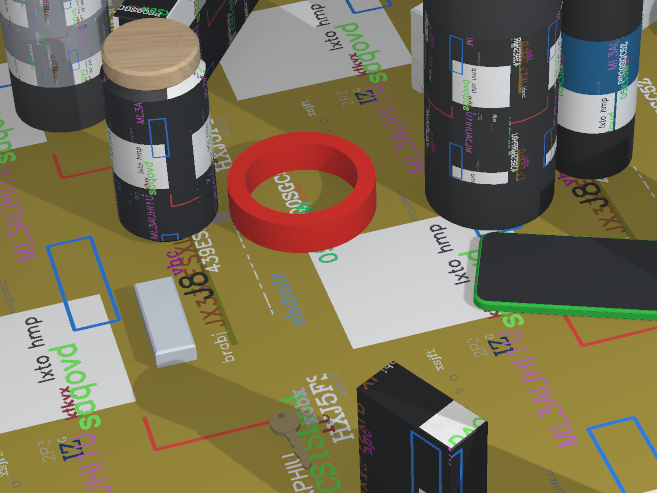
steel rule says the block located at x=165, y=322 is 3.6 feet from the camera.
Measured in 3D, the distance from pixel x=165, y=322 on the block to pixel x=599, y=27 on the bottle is 0.9 feet.
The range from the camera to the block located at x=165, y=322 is 3.6 feet.
